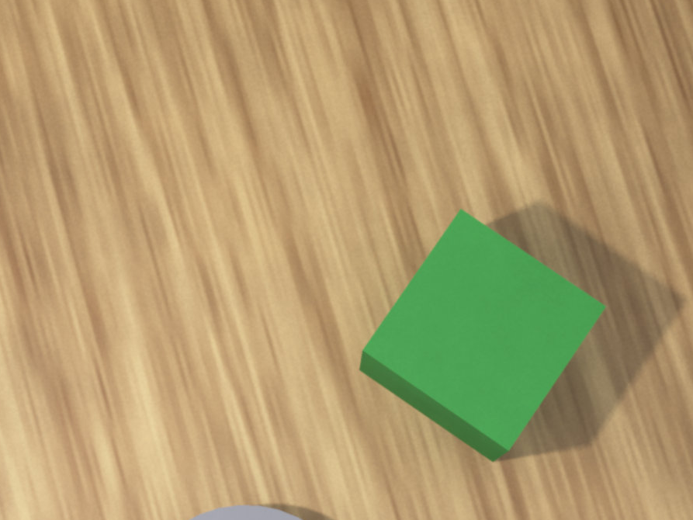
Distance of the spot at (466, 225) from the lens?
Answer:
507 millimetres
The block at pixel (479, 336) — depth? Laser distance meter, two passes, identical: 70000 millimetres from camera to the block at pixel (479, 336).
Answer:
I think there's been a mix-up: it looks like 502 millimetres, not 70000 millimetres.
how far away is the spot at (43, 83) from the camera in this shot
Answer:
562 millimetres
